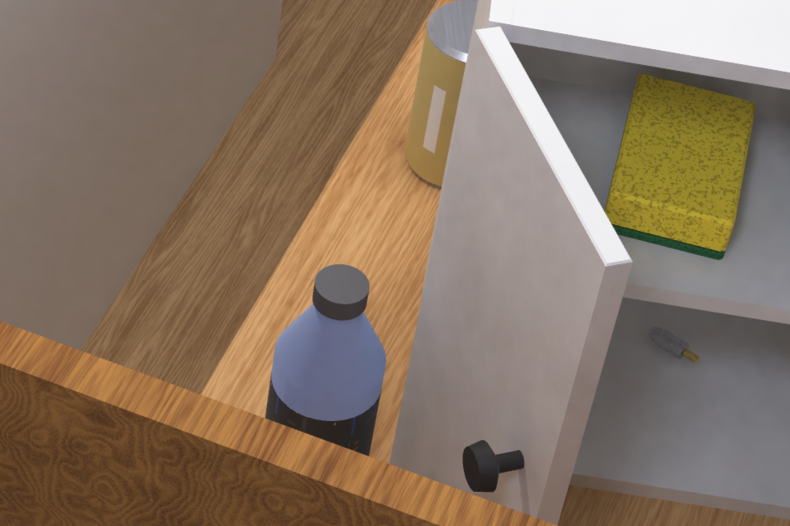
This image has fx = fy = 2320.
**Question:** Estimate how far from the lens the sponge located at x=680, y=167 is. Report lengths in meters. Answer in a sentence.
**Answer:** In camera coordinates, the sponge located at x=680, y=167 has a depth of 1.35 m.

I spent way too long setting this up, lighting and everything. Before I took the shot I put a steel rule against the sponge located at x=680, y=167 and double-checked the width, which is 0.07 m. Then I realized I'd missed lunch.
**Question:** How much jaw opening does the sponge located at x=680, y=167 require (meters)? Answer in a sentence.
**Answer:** The physical width of the sponge located at x=680, y=167 comes out to 0.07 m.

